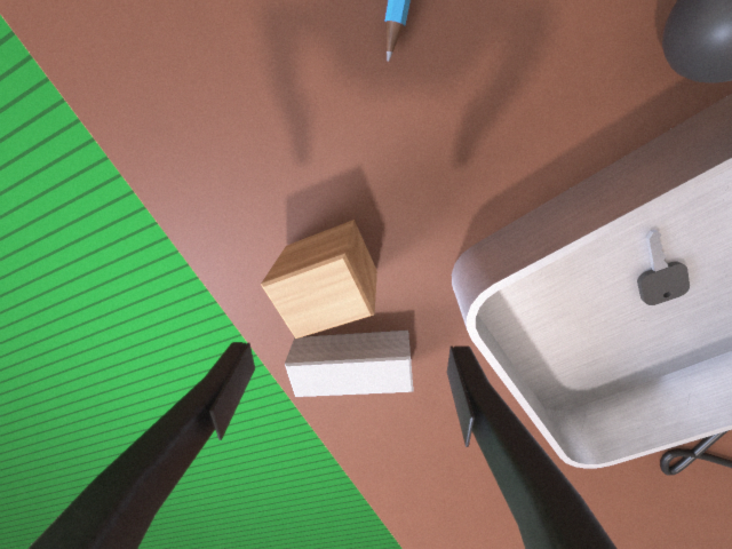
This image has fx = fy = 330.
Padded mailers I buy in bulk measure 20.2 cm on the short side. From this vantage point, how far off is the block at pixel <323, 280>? 15.2 cm
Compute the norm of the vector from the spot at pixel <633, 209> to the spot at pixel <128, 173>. 24.6 cm
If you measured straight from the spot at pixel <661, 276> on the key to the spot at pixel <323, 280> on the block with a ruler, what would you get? 19 cm
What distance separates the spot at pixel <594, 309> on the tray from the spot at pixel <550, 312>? 2.5 cm
